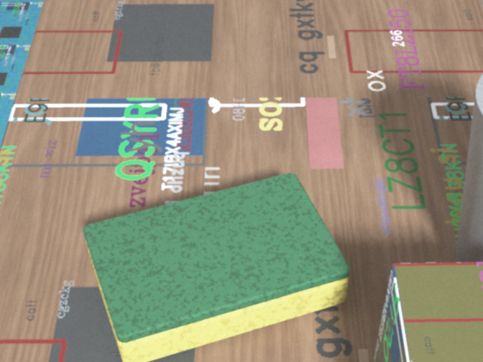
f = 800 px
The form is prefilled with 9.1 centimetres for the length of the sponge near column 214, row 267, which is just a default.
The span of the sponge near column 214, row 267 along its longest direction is 10.9 centimetres.
